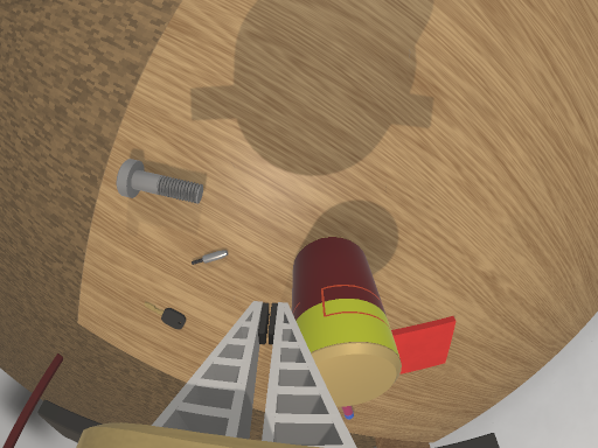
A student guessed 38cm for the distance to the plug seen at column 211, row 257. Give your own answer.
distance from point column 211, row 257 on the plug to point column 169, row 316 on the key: 10.4cm.
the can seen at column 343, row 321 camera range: 15.2cm.
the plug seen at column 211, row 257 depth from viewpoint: 24.6cm.
